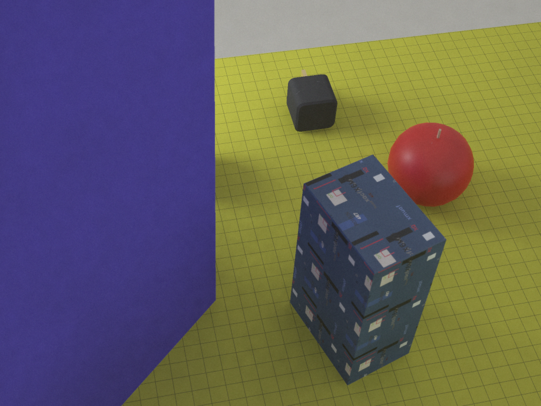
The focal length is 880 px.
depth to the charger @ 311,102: 88.5 centimetres
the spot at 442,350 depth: 75.9 centimetres
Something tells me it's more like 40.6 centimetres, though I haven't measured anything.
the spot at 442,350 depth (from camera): 75.9 centimetres
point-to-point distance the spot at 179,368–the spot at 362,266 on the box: 20.6 centimetres
